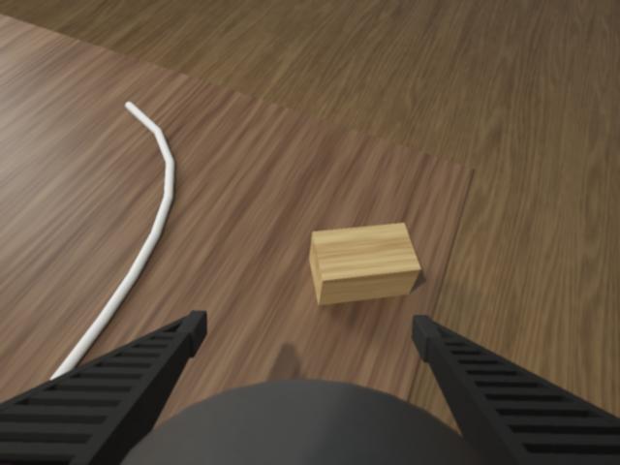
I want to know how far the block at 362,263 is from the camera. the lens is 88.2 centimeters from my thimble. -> 24.6 centimeters
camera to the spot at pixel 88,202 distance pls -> 29.4 centimeters
